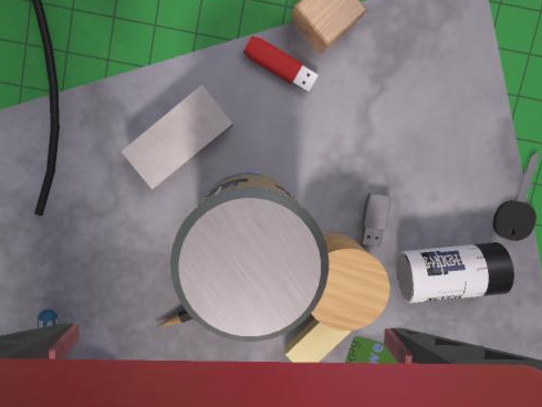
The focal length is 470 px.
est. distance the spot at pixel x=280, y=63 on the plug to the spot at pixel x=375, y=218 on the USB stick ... 0.115 metres
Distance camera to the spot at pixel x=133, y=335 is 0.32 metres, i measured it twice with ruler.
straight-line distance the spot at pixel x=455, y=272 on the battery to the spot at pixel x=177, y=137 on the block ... 0.19 metres
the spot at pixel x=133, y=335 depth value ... 0.32 metres
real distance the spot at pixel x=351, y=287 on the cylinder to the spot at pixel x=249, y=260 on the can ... 0.102 metres
